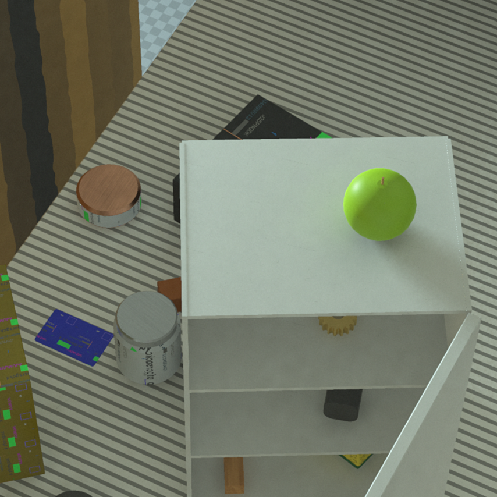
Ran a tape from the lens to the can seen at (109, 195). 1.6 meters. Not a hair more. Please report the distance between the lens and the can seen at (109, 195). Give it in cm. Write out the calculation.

Distance ~ 160.0 cm (given)
So the depth is 160.0 cm.
